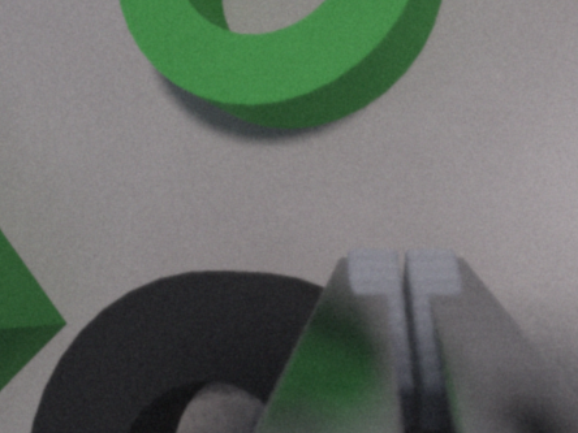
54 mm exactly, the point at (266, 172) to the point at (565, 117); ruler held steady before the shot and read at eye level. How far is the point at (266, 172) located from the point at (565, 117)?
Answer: 54 mm
